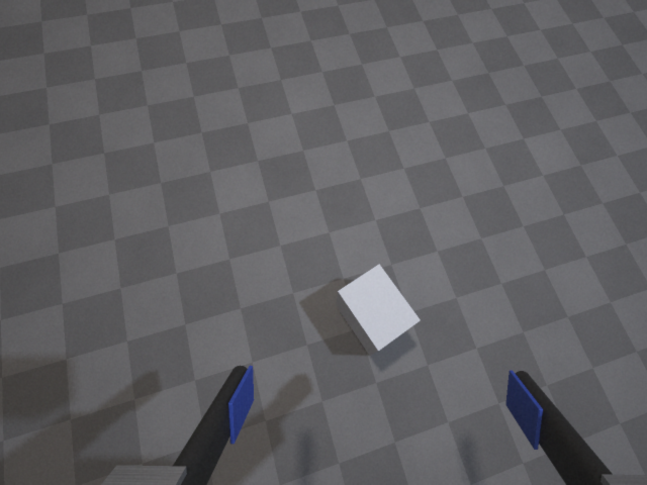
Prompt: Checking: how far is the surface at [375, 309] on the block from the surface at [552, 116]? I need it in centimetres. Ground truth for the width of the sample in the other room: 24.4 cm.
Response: 27.7

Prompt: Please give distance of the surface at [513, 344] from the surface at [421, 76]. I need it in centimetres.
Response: 26.4

